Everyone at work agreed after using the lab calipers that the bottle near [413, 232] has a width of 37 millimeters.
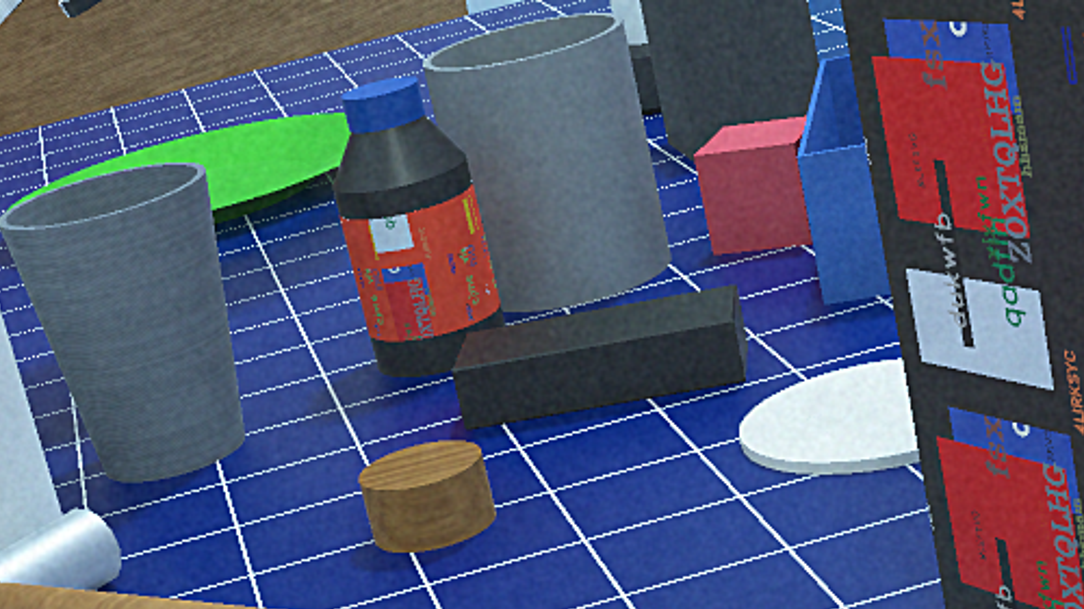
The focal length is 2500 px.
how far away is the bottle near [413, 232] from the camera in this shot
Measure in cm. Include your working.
Actual size ≈ 3.7 cm (from the question)
Edge pixels: (348, 242), (478, 209)
Apparent size = √((478 - 348)² + (242 - 209)²) = 134 px
Distance = focal length × actual size / apparent size = 2500 × 3.7 / 134 = 69.0 cm
